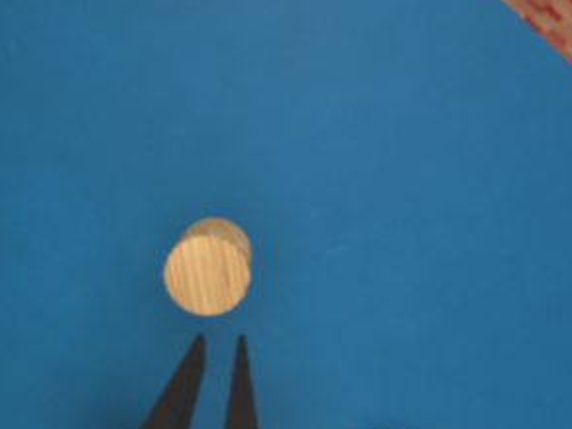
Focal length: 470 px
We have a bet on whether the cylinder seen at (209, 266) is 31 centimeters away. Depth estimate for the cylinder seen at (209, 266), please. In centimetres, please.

around 24.4 centimeters

